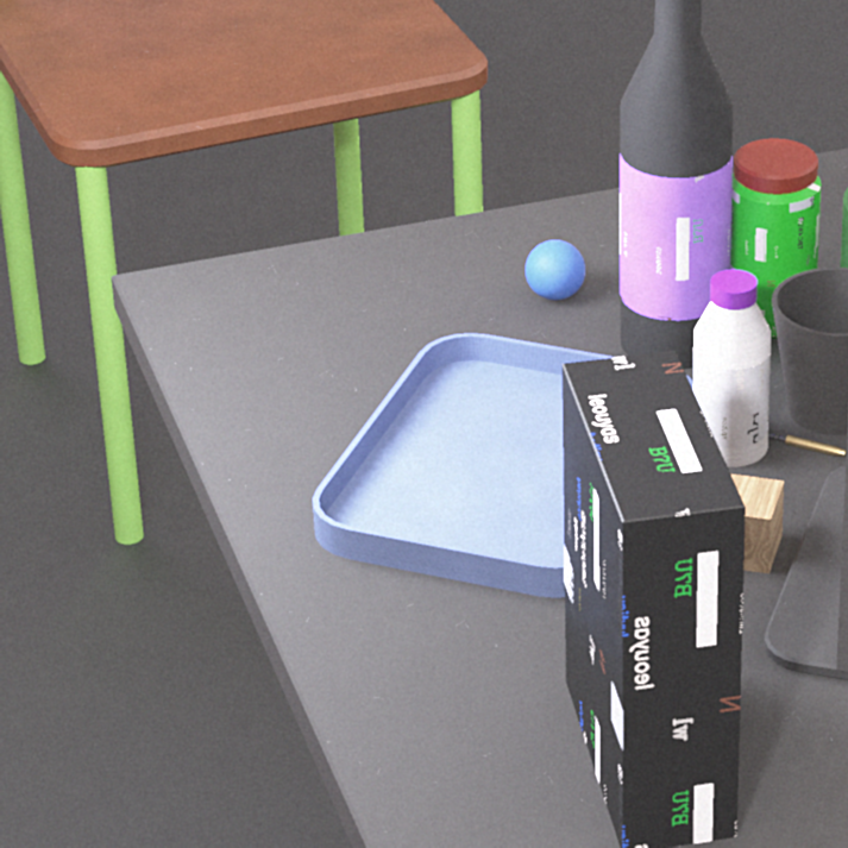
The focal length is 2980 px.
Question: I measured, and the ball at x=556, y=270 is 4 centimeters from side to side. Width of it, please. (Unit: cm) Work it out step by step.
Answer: Actual size = 4.0 cm (from the question)
There's nothing to calculate: the width is 4.0 cm.
